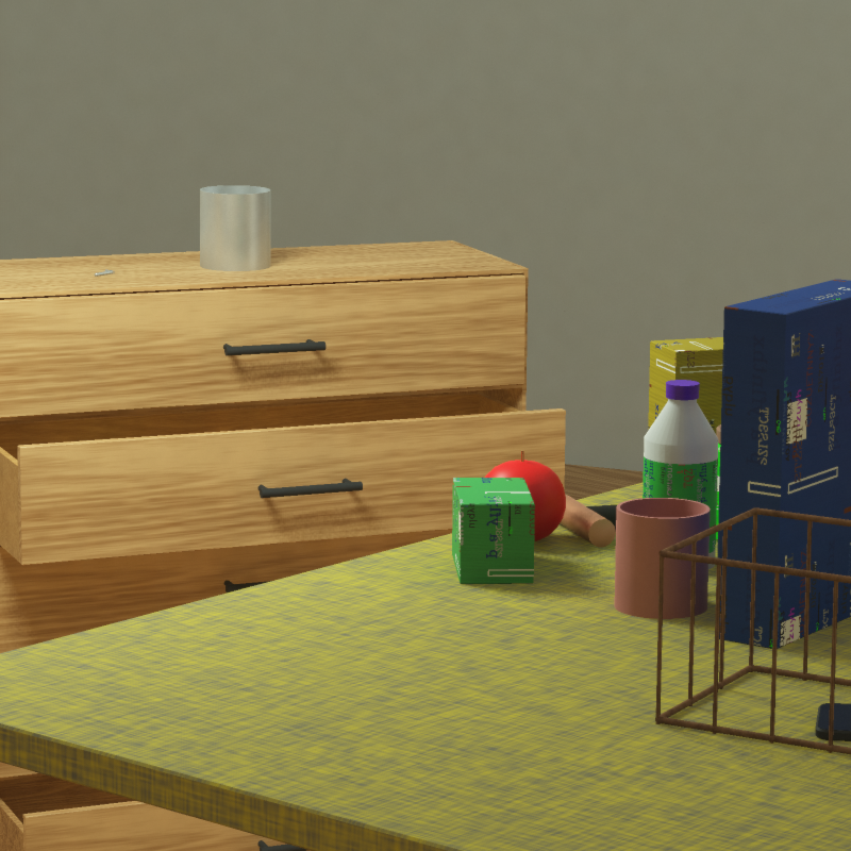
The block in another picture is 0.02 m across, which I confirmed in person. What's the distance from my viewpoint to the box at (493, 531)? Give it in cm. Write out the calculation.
Actual size ≈ 7.1 cm
Edges: (452, 530), (533, 530)
Size in pixels = 533 − 452 = 81 px
Focal length ≈ 3230 px
Depth = focal length × actual size / size in pixels = 3230 × 7.1 / 81 = 283.1 cm
